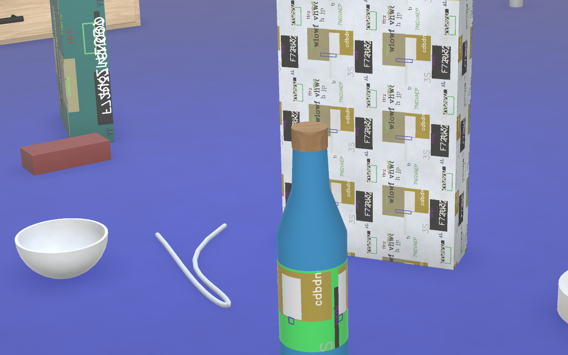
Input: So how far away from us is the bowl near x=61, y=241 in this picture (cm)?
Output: 133.8
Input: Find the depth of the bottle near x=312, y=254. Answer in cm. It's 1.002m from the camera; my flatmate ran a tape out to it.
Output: 100.2
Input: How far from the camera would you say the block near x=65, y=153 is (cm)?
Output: 162.2
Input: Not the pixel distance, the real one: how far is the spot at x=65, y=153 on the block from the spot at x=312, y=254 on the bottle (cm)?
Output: 70.2
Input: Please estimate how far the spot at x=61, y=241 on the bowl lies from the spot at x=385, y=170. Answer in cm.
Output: 36.5
